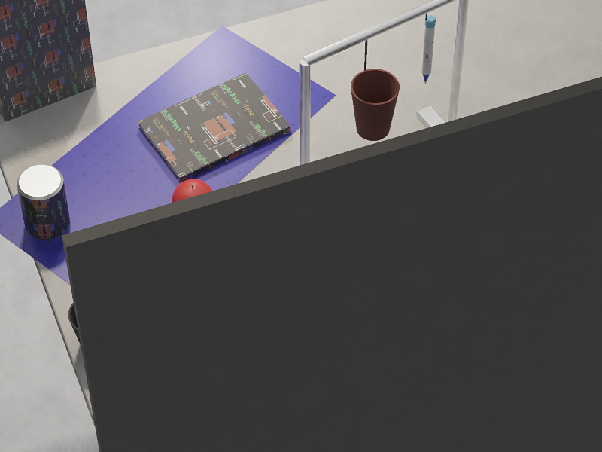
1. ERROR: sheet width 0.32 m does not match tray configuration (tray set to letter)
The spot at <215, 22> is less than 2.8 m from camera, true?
No.
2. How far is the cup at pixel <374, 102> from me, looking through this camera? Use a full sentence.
In camera coordinates, the cup at pixel <374, 102> has a depth of 2.73 m.
